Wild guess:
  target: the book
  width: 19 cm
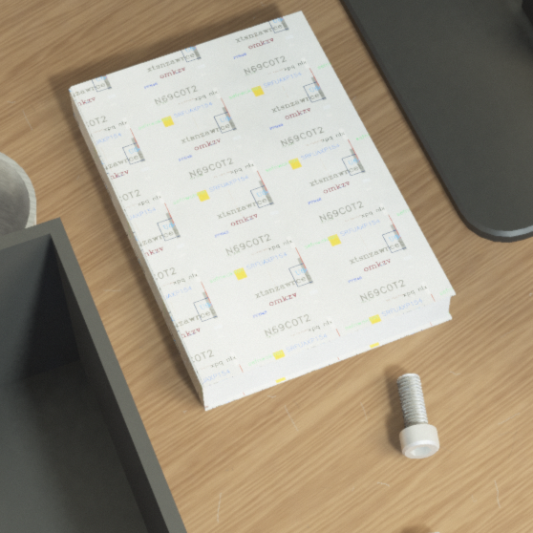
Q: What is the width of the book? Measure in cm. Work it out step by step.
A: Distance from the camera ~ 88.4 cm
Edges: (138, 257), (377, 151)
Size in pixels = sqrt((377 - 138)**2 + (257 - 151)**2) = 261 px
Focal length ~ 1700 px
Real size = distance from the camera * size in pixels / focal length = 88.4 * 261 / 1700 = 13.6 cm
